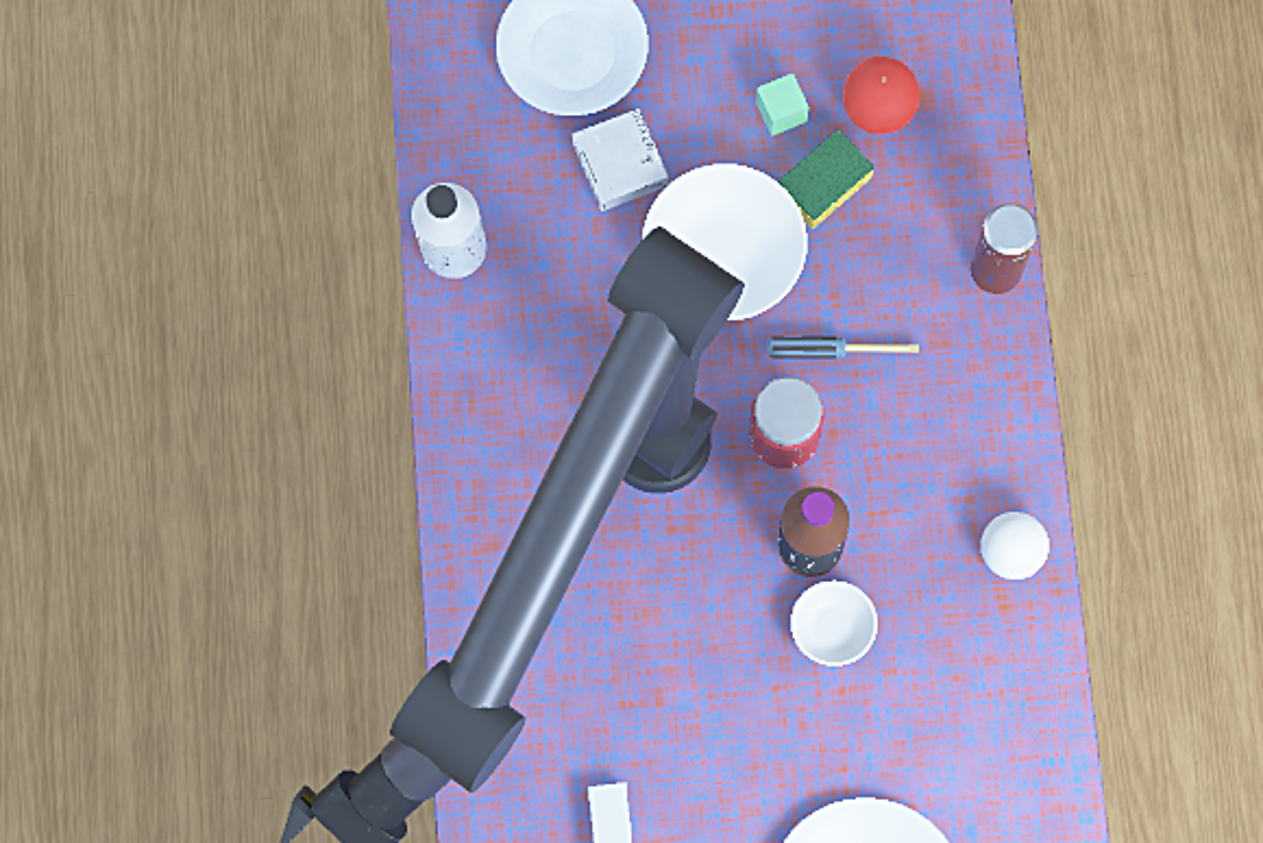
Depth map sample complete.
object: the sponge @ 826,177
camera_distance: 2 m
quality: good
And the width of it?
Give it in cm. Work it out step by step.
Depth = 200.0 cm (as stated)
Endpoints: (807, 157), (843, 198)
Size in the image = √((843 - 807)² + (198 - 157)²) = 55 px
Focal length ≈ 2620 px
Real size = depth · size in the image / focal length = 200.0 · 55 / 2620 = 4.2 cm
